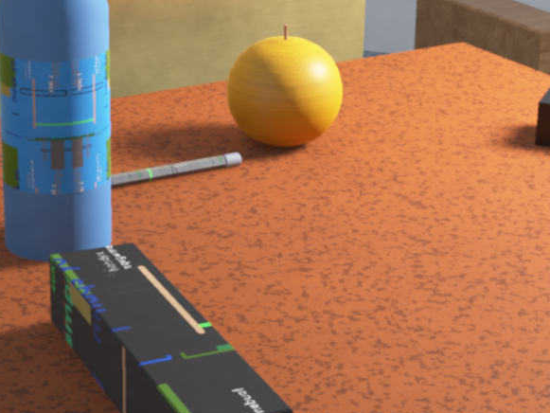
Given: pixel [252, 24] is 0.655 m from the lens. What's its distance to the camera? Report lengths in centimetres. 65.5 cm.
